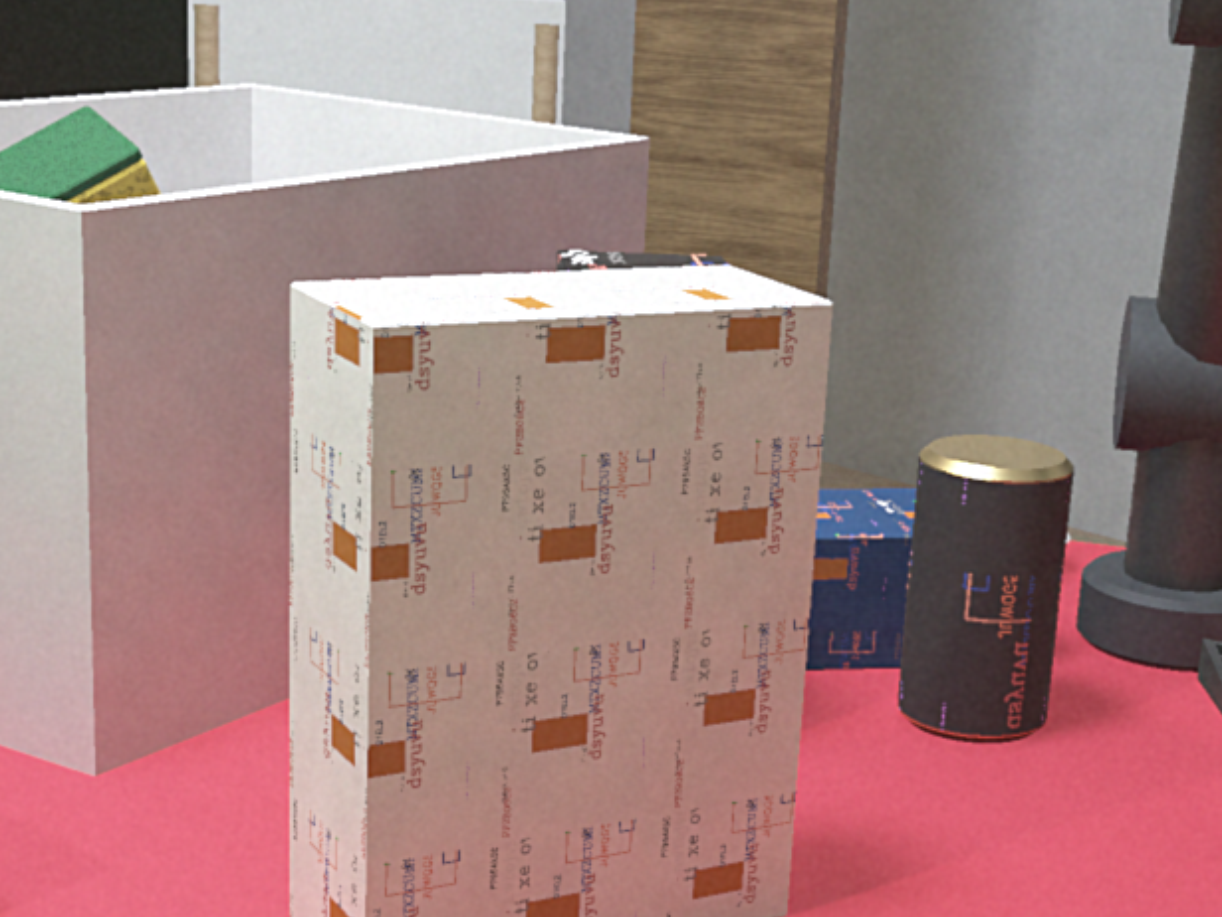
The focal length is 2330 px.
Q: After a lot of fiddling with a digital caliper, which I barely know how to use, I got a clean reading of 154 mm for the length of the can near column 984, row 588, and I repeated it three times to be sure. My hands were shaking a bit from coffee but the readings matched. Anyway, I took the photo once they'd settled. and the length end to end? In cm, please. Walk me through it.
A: Real span ≈ 15.4 cm, as given
So the length is 15.4 cm.
